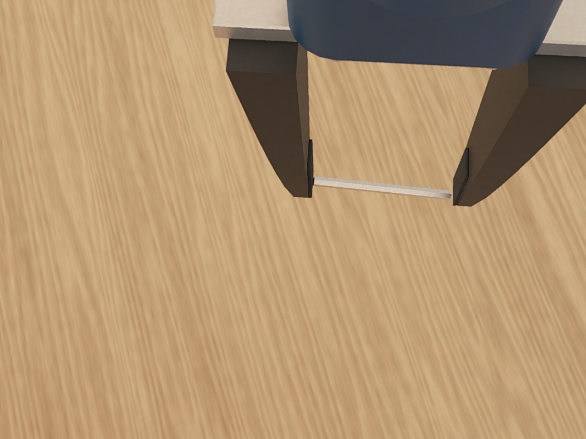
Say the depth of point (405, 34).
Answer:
0.17 m.
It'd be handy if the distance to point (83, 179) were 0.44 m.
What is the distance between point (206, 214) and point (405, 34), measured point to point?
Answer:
1.32 m.
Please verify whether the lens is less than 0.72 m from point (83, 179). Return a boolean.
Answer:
False
